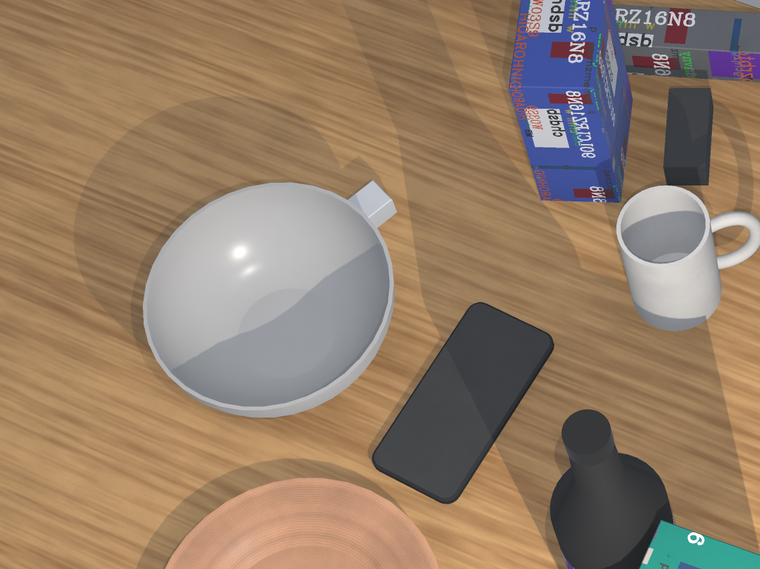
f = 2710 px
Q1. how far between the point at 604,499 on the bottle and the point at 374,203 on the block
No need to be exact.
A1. About 45cm apart.

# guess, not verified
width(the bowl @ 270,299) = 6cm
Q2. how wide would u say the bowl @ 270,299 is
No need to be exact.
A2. I'd say 19cm.

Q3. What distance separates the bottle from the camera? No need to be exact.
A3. Approximately 168cm.

